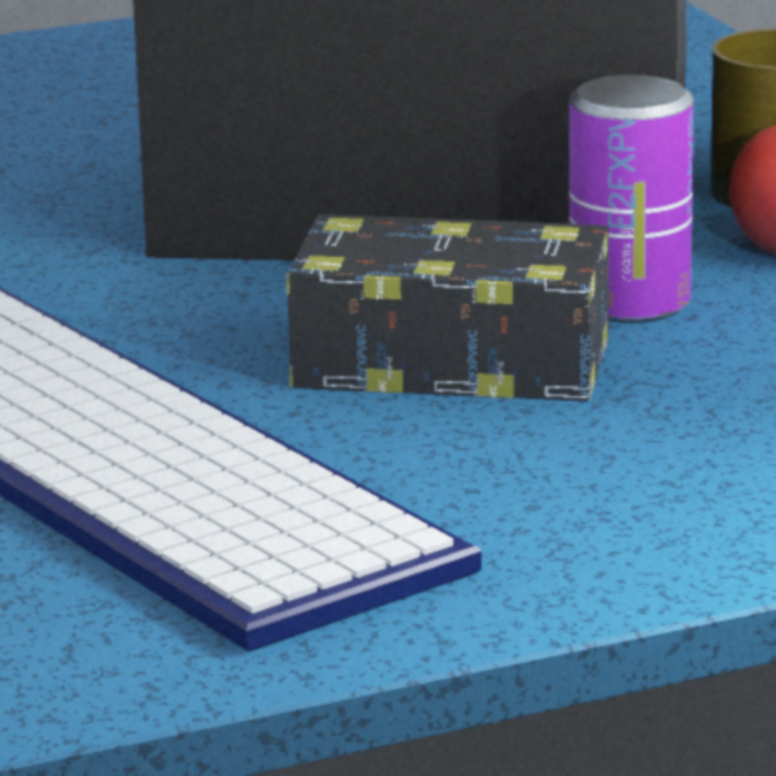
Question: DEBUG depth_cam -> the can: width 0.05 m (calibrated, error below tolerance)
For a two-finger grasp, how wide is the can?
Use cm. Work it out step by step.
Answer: Actual span = 5.0 cm (from the question)
Answer: 5.0 cm
